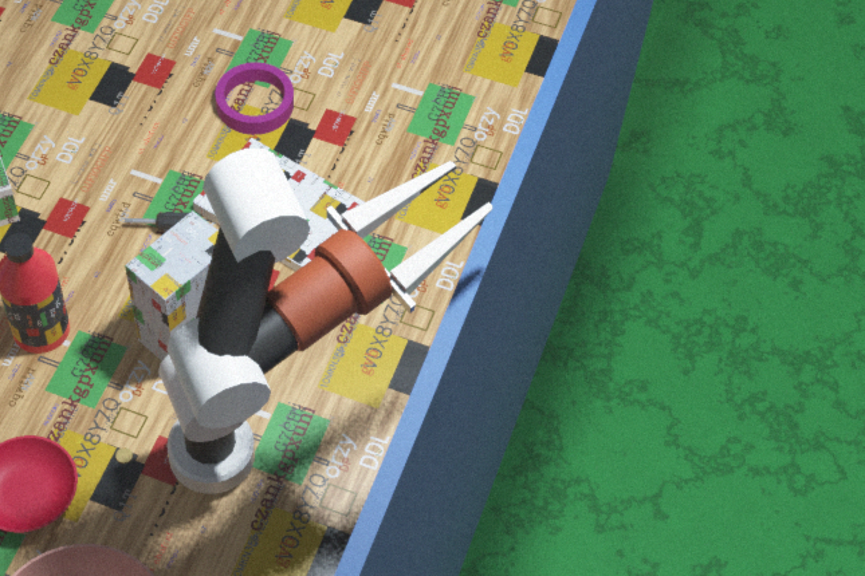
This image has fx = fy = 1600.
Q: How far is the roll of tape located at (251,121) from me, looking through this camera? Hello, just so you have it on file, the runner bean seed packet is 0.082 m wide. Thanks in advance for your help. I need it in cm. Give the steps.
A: True span ≈ 9.5 cm
Opposite edges: (216, 99), (293, 99)
Span in pixels = 293 - 216 = 77 px
Depth = focal length × true span / span in pixels = 1600 × 9.5 / 77 = 197.4 cm
